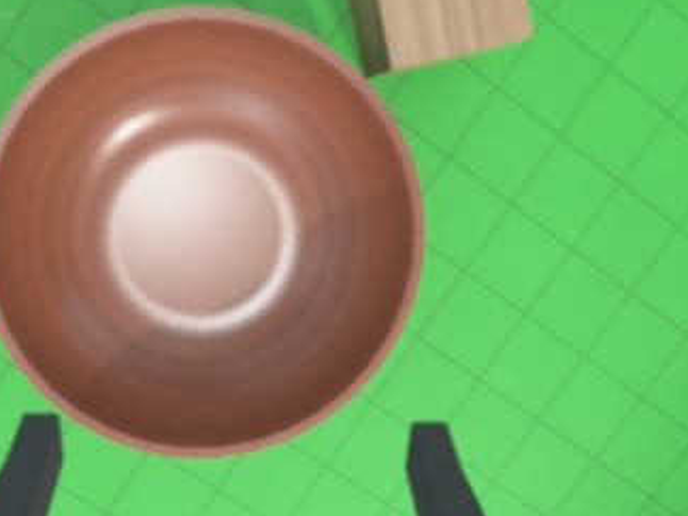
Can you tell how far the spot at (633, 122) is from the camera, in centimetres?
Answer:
28.7 centimetres
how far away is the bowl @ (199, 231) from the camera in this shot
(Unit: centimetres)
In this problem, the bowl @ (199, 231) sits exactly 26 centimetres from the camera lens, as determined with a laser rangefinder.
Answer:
26 centimetres
